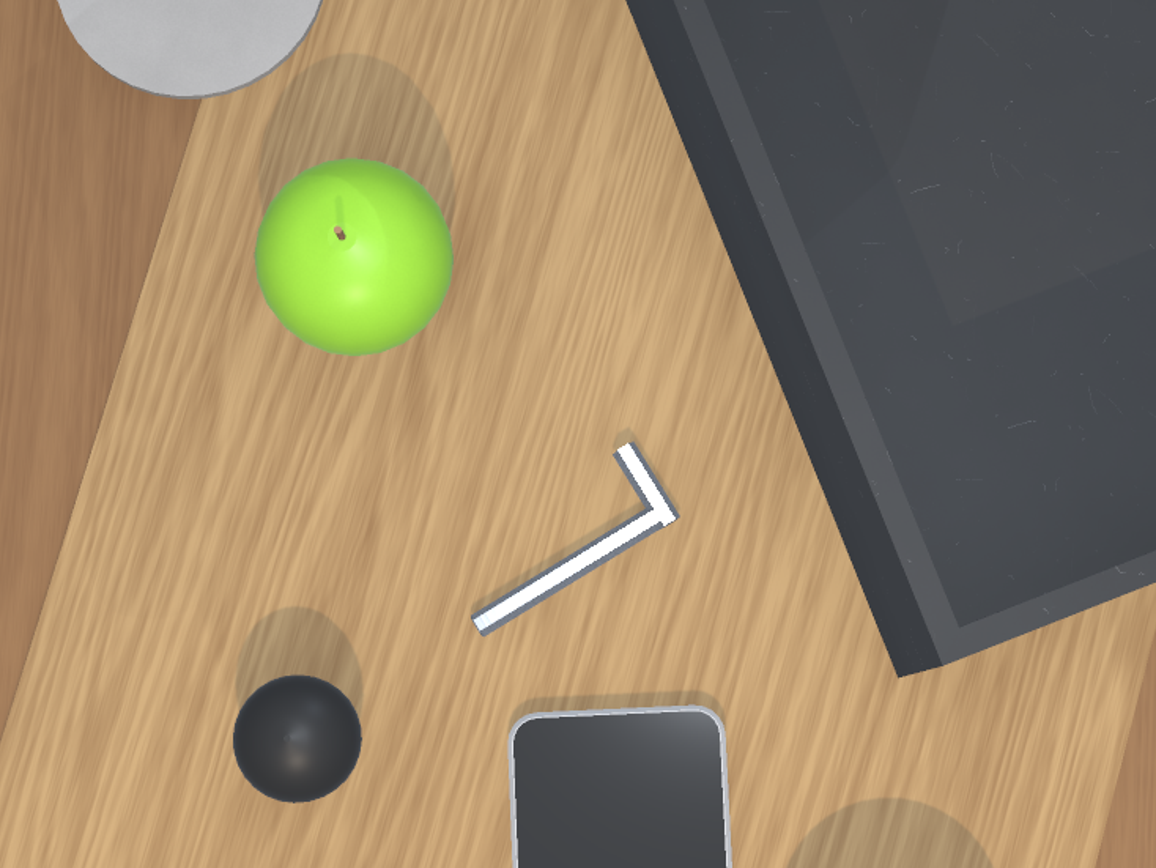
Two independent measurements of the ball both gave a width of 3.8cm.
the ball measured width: 3.8cm
